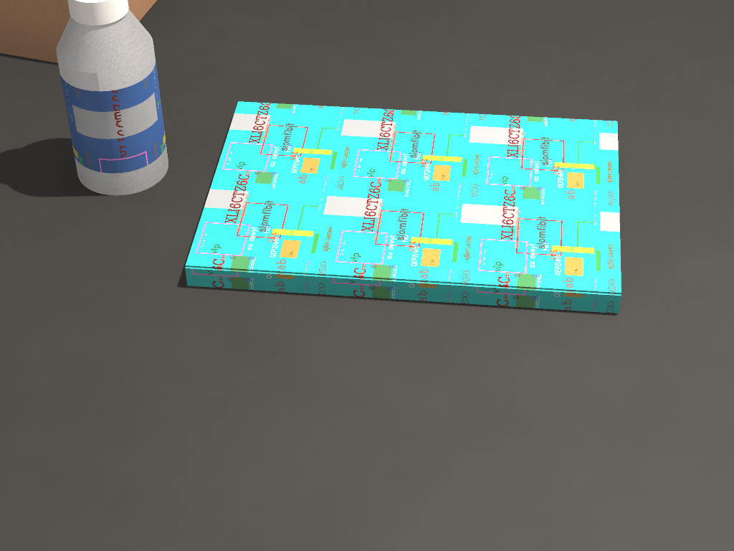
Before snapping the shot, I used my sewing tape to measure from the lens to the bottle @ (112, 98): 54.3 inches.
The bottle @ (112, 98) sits 54.3 inches from the camera.
